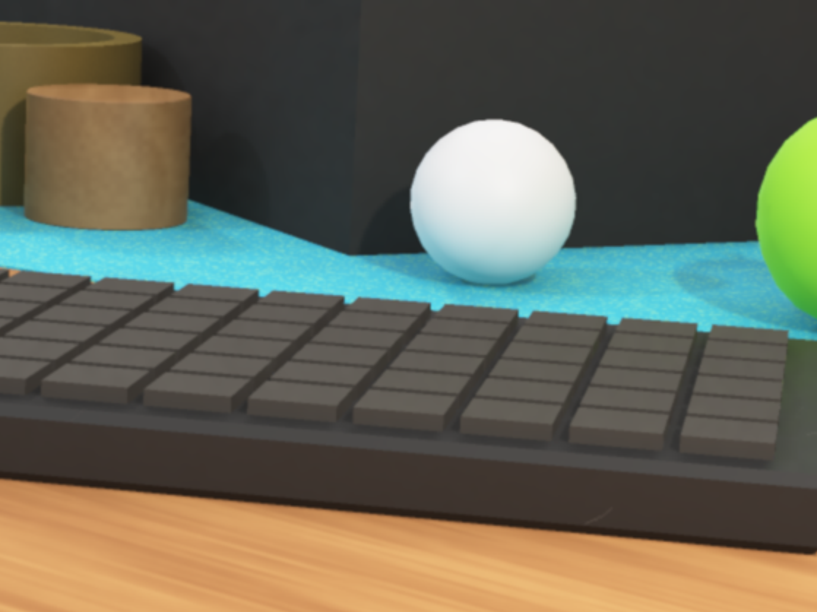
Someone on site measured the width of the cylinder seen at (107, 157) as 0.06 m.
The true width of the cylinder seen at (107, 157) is 0.06 m.
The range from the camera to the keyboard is 0.6 m.
